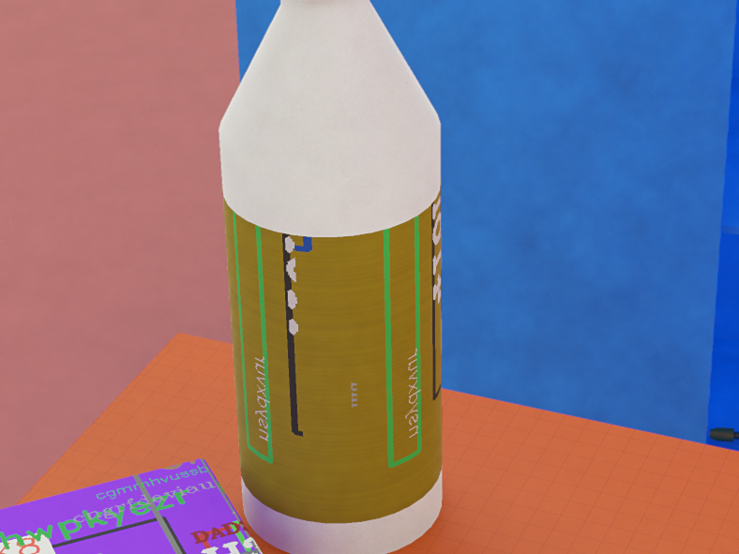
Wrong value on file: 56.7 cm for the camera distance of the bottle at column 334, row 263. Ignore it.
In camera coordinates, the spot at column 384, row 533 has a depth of 67.1 cm.
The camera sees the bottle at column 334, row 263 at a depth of 61.7 cm.
